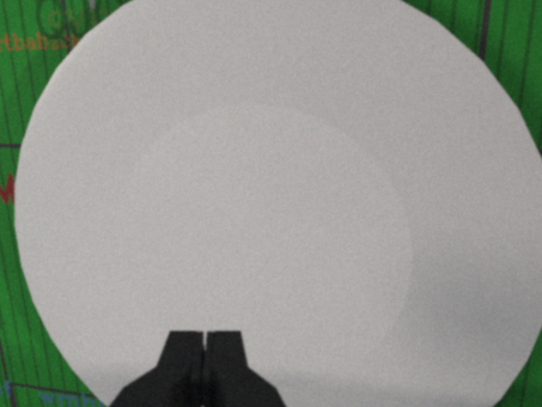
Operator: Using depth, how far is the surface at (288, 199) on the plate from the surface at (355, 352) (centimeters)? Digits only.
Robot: 8.6
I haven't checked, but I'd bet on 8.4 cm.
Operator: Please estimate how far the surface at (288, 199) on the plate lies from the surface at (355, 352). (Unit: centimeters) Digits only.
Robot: 8.6
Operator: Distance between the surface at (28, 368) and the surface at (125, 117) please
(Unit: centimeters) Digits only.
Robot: 18.2
